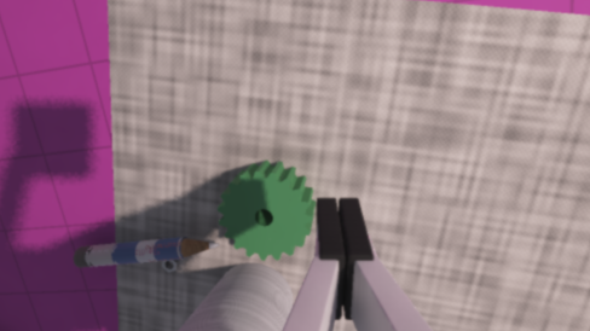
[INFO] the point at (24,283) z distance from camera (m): 0.249
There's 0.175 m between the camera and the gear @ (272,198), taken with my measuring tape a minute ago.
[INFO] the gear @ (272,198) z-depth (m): 0.175
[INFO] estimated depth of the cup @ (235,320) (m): 0.158
